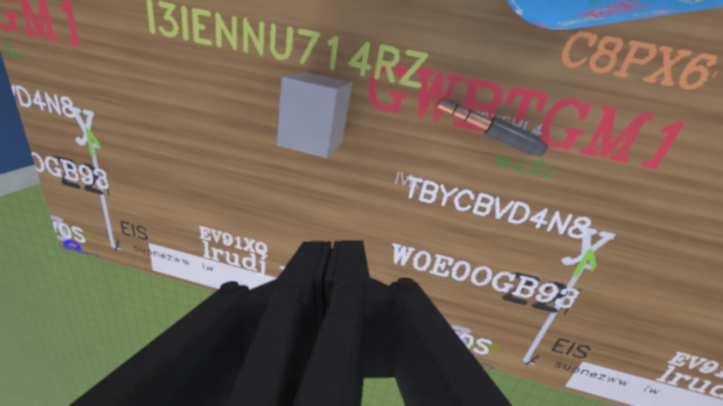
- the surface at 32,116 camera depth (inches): 9.2
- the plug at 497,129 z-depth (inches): 6.6
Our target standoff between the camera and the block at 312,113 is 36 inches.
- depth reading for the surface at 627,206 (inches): 7.2
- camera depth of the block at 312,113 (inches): 6.3
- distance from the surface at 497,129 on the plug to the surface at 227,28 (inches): 6.2
